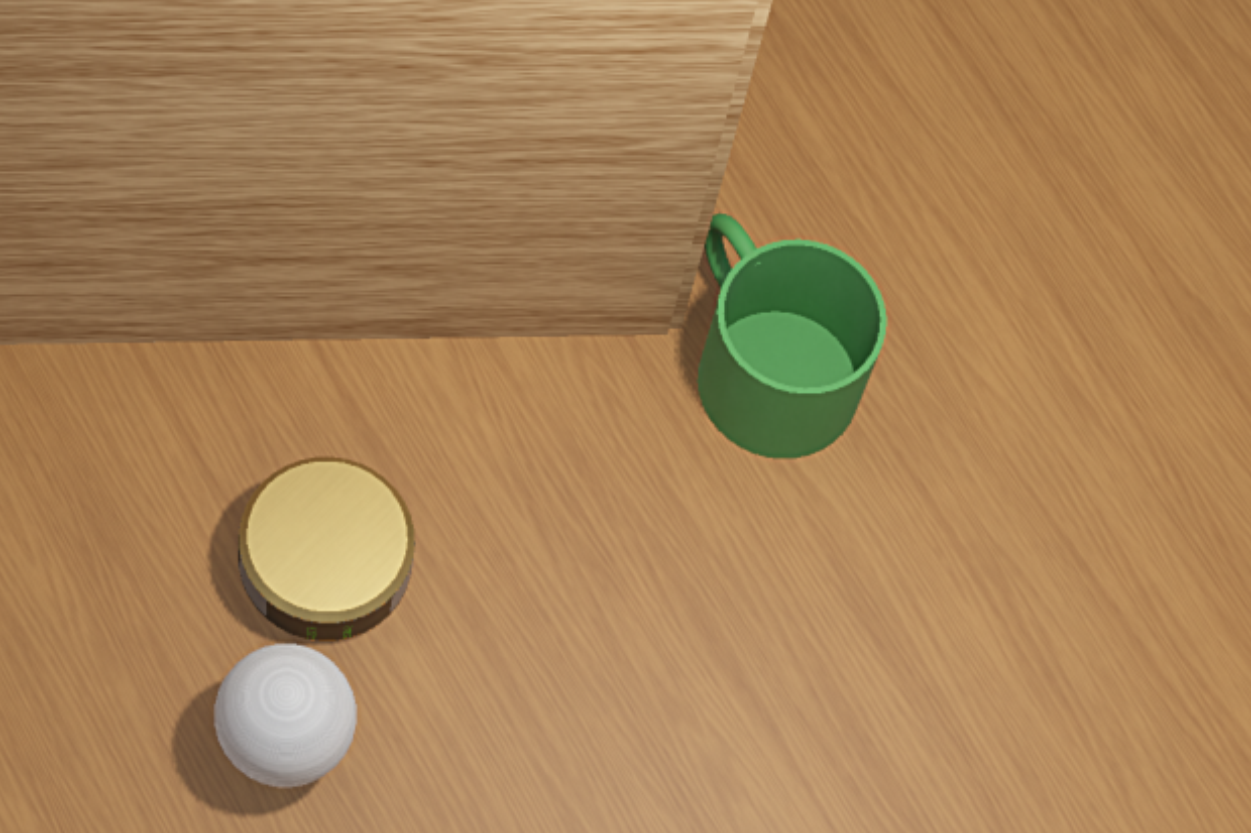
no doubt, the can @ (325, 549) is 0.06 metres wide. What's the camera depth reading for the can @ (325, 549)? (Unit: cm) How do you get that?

Actual size ≈ 6.0 cm (from the question)
Opposite edges: (239, 549), (412, 549)
Apparent size = 412 − 239 = 173 px
Focal length ≈ 3830 px
Distance = focal length × actual size ÷ apparent size = 3830 × 6.0 ÷ 173 = 132.8 cm
